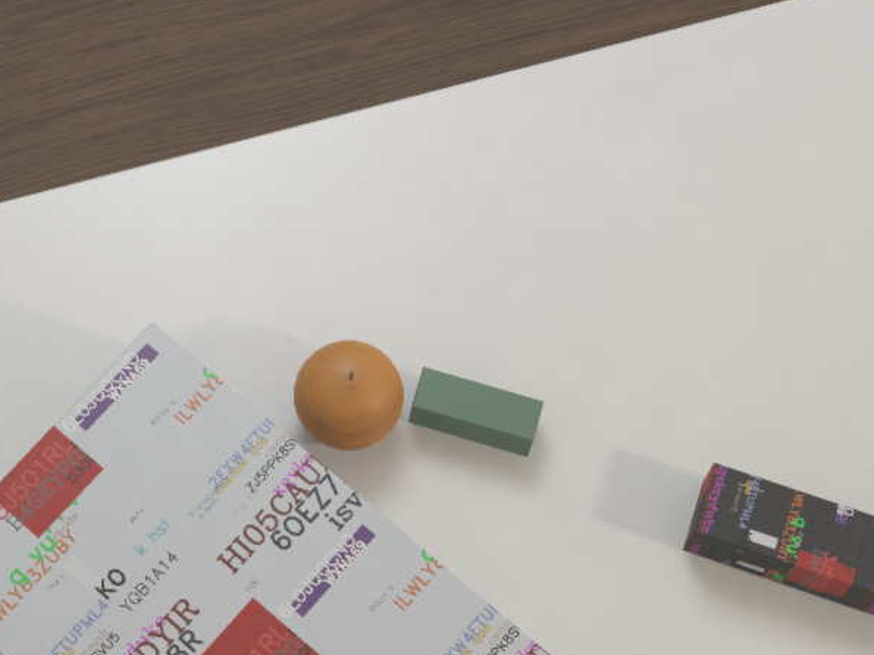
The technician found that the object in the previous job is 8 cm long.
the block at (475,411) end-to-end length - 7 cm
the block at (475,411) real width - 3 cm
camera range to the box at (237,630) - 149 cm
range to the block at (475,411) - 156 cm
